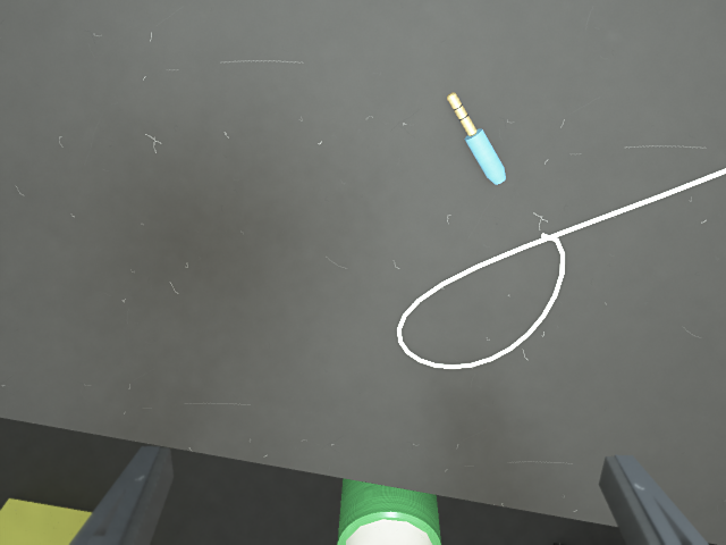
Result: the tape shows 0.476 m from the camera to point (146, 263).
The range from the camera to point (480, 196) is 0.447 m.
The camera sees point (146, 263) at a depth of 0.476 m.
